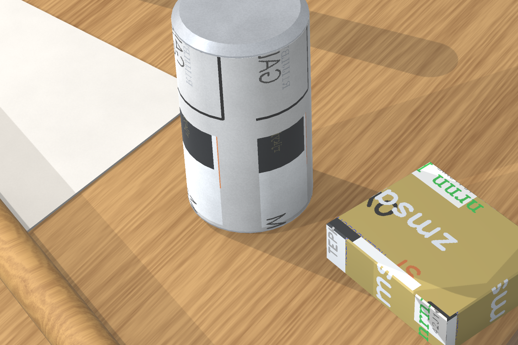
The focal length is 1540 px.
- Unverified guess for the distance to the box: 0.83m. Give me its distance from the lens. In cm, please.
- The scene depth at the box is 74.4 centimetres.
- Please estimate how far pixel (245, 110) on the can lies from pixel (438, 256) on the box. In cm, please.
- The distance from pixel (245, 110) on the can to pixel (438, 256) on the box is 11.7 centimetres.
